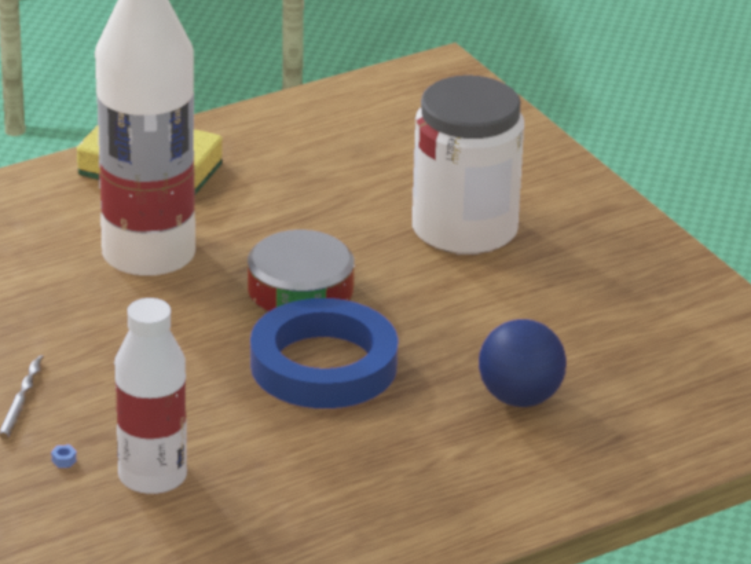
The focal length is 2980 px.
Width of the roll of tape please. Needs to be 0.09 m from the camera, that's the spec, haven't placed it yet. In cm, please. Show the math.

Distance ≈ 227.6 cm
Opposite edges: (251, 353), (396, 353)
Size in pixels = 396 - 251 = 145 px
Real size = distance × size in pixels / focal length = 227.6 × 145 / 2980 = 11.1 cm
